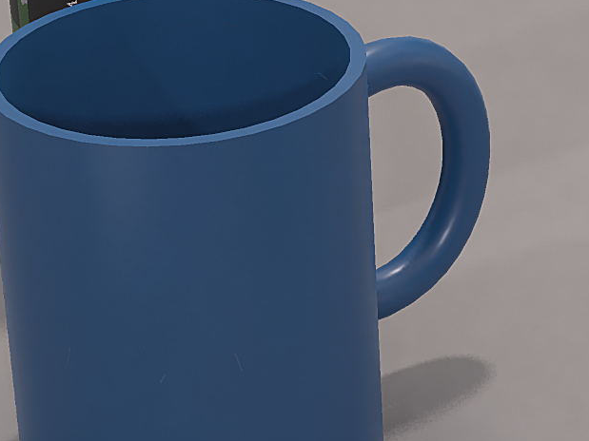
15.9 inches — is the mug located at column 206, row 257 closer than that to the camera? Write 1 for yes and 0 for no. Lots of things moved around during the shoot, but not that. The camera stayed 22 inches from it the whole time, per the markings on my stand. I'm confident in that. 0
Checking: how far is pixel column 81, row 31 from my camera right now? 23.9 inches
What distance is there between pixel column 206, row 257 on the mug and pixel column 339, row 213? 1.1 inches
